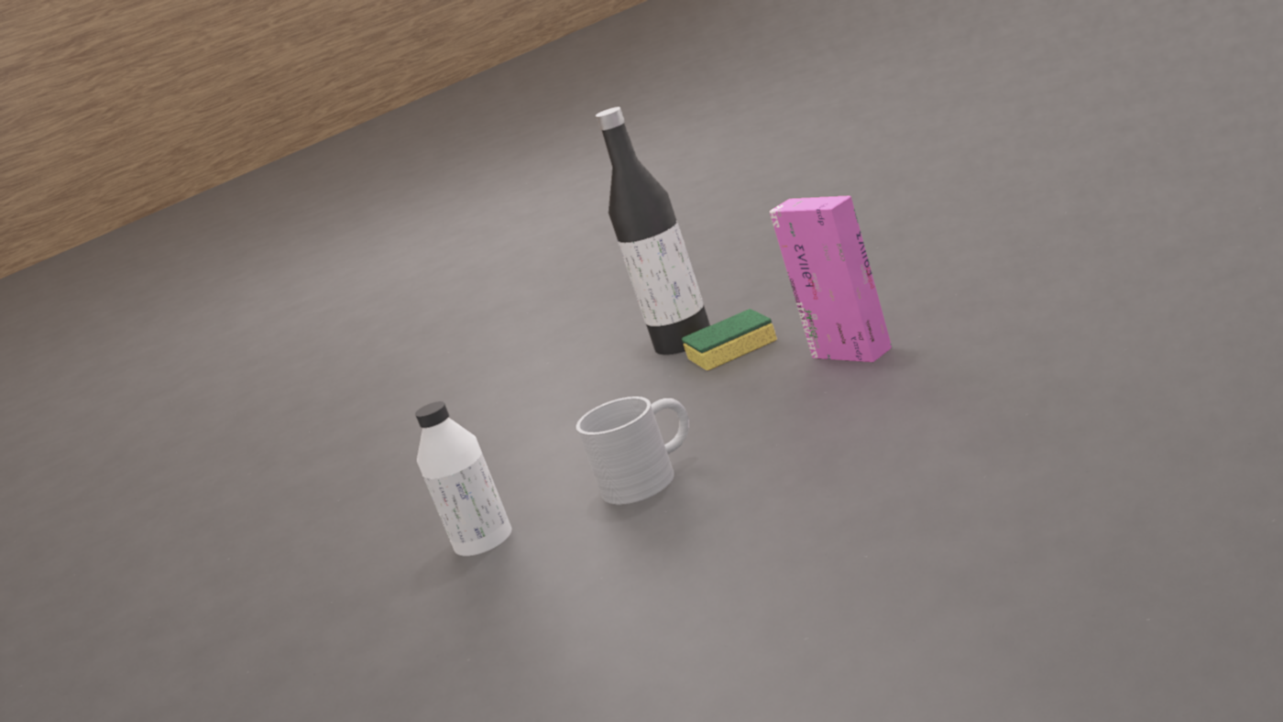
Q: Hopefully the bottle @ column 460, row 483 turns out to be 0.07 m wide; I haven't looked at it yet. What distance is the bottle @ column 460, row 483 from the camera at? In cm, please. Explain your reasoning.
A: Physical size ≈ 5.9 cm
Edge pixels: (428, 489), (486, 466)
Size in pixels = √((486 − 428)² + (489 − 466)²) = 62 px
Focal length ≈ 1340 px
Distance = focal length × physical size / size in pixels = 1340 × 5.9 / 62 = 127.5 cm
